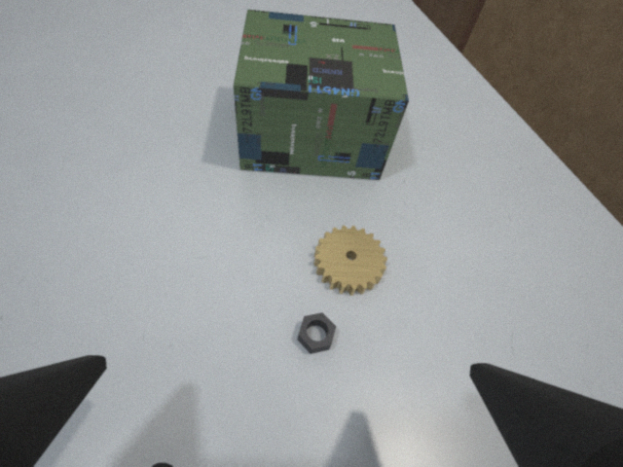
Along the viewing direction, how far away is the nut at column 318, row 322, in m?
0.19
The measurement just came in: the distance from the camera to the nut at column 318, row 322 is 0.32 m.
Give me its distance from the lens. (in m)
0.32
